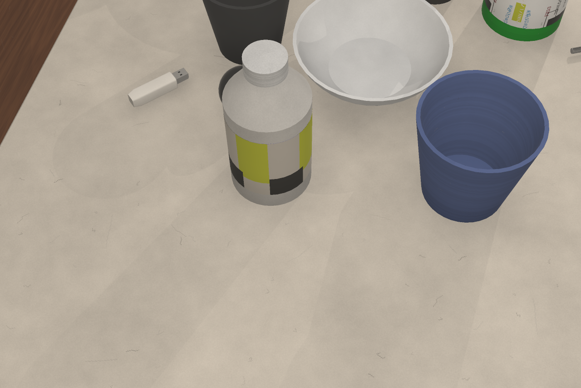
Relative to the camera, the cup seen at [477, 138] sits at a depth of 627 mm.
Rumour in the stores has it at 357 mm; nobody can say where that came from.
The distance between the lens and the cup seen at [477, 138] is 627 mm.
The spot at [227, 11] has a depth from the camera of 637 mm.
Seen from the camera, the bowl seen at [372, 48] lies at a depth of 705 mm.
